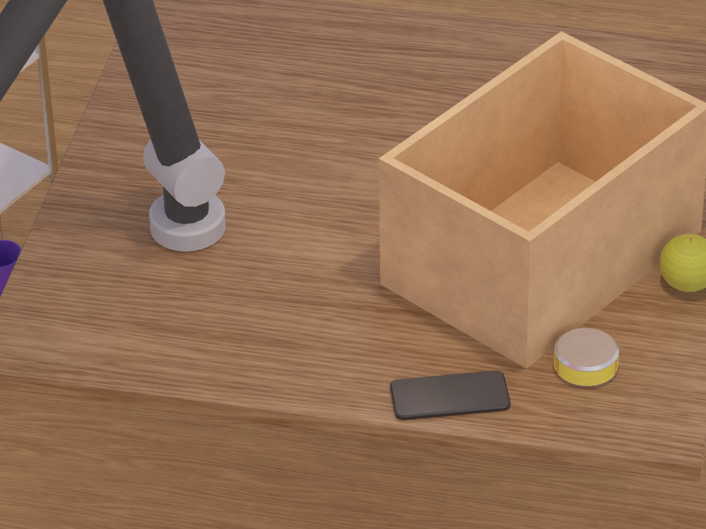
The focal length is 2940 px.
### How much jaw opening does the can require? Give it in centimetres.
~8 centimeters

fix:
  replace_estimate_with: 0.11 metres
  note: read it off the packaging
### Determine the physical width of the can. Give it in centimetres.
11 centimeters

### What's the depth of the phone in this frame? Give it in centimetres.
~505 centimeters

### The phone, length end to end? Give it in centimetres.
~20 centimeters

